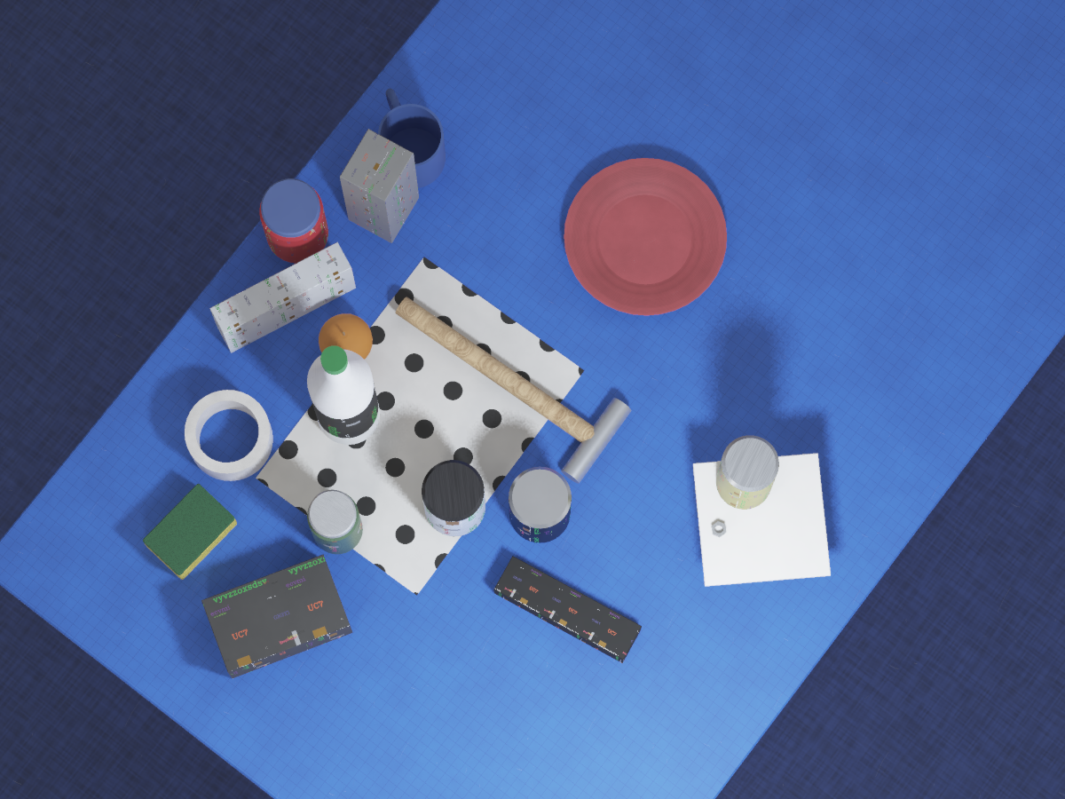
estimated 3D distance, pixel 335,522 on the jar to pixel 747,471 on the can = 0.49 metres
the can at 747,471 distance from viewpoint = 3.69 metres
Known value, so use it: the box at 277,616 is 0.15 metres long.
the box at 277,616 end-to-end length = 0.15 metres
